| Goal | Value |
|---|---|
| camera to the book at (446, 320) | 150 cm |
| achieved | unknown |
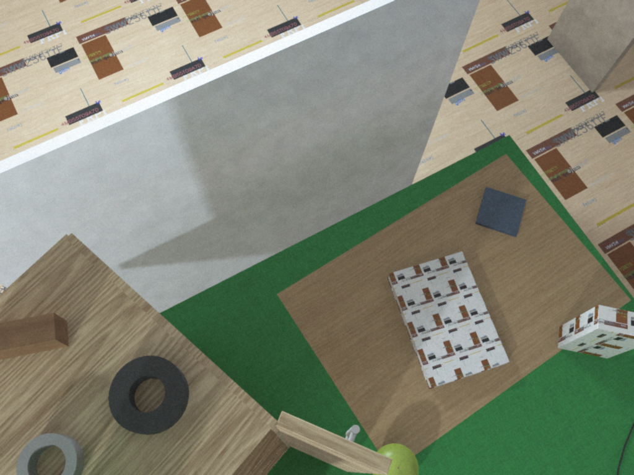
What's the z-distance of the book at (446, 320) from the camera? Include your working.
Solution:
Actual span ≈ 16.1 cm
Edges: (408, 333), (485, 304)
Apparent span = √((485 - 408)² + (333 - 304)²) = 82 px
Focal length ≈ 600 px
Distance from the camera = focal length · actual span / apparent span = 600 · 16.1 / 82 = 117.8 cm
